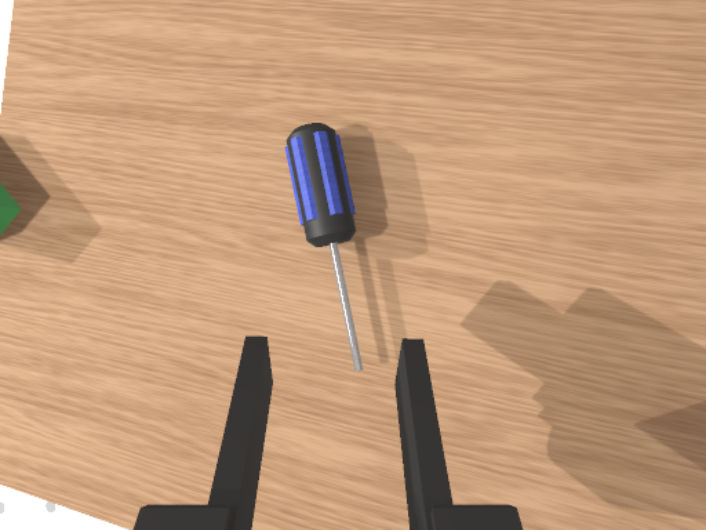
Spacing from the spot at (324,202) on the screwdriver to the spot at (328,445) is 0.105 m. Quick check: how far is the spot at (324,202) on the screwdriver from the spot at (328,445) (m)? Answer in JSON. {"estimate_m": 0.105}
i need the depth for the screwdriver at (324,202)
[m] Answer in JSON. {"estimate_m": 0.169}
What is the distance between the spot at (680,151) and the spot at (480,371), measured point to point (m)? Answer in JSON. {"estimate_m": 0.11}
